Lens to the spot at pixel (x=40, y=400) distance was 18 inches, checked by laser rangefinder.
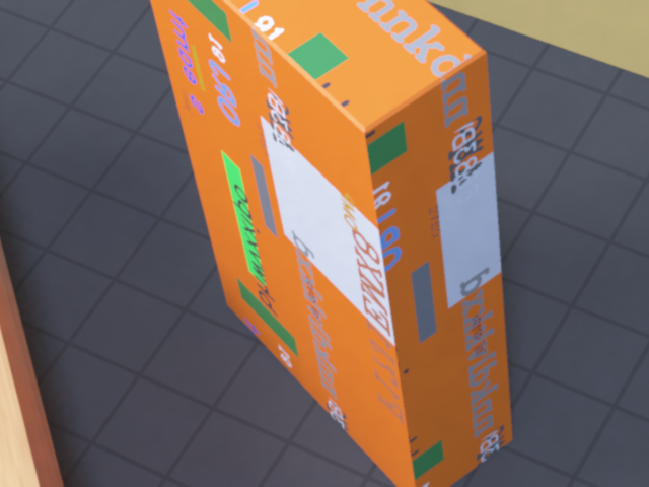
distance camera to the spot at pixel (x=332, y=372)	17 inches.
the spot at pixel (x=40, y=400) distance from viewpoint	18 inches.
